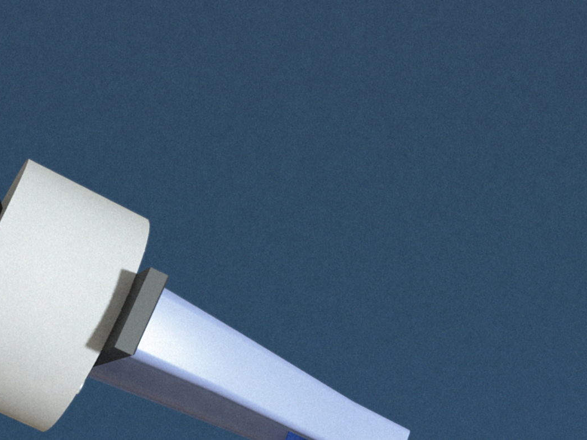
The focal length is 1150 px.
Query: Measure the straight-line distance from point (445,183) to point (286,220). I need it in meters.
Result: about 0.438 m
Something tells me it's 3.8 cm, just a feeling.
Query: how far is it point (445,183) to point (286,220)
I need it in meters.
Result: about 0.438 m
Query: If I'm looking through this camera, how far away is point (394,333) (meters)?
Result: about 2.228 m
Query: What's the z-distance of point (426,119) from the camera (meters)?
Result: about 3.162 m
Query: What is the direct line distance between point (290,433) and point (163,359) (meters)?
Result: about 0.08 m
